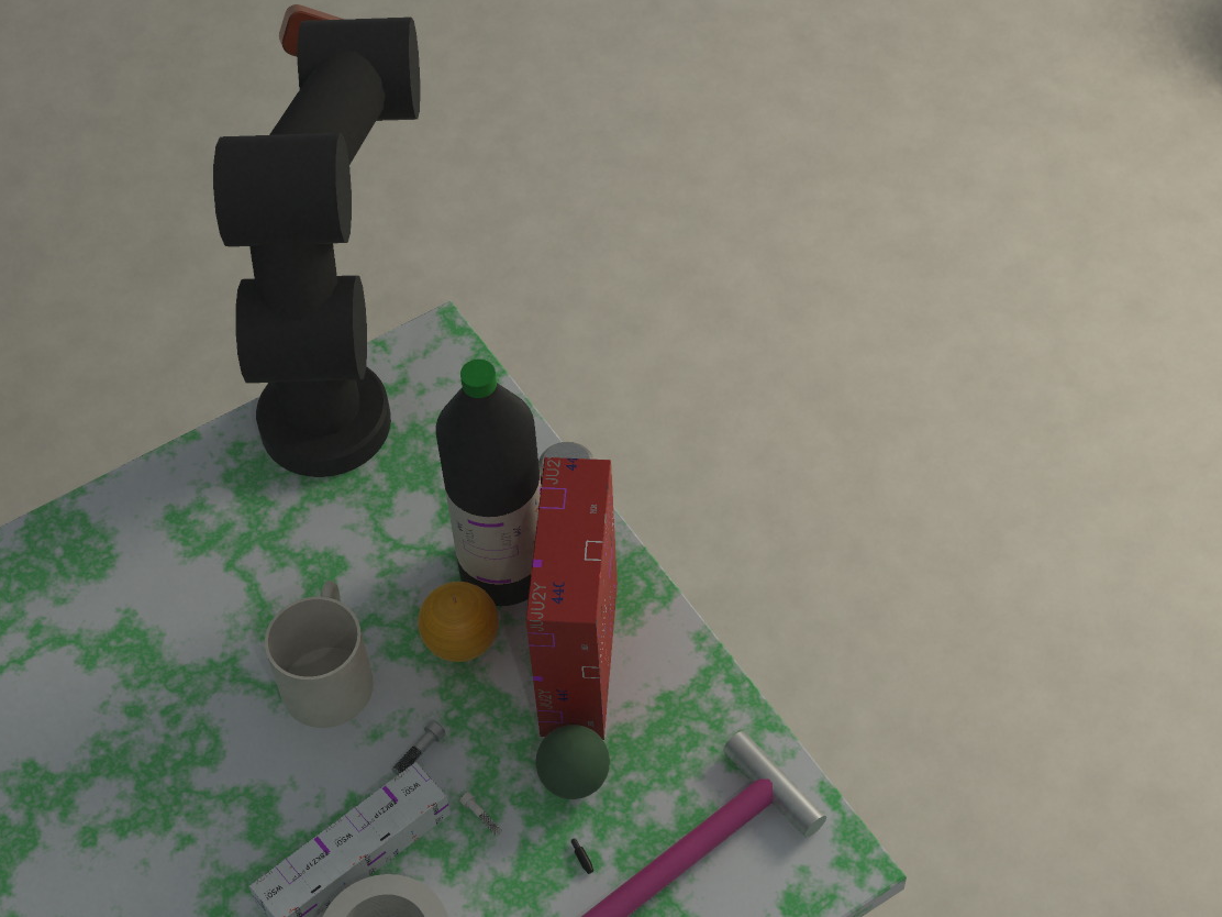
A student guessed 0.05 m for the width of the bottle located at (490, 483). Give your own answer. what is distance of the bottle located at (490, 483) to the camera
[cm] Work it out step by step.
Actual size ≈ 8.6 cm
Edges: (445, 487), (540, 477)
Apparent size = sqrt((540 - 445)^2 + (487 - 477)^2) = 96 px
Focal length ≈ 2030 px
Depth = focal length * actual size / apparent size = 2030 * 8.6 / 96 = 181.9 cm
